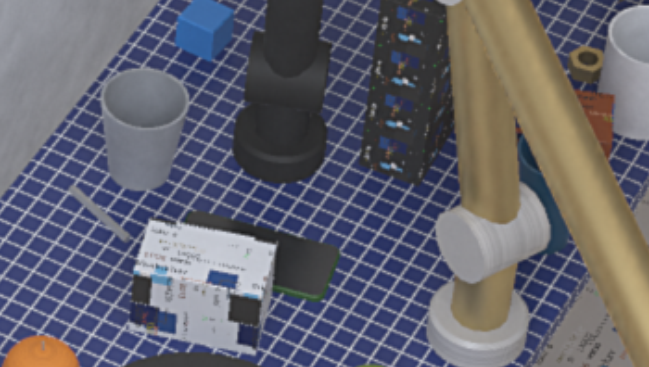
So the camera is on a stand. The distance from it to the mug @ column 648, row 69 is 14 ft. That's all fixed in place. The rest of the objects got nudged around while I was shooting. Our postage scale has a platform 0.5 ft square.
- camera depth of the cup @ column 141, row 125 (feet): 13.9
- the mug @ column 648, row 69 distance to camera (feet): 14
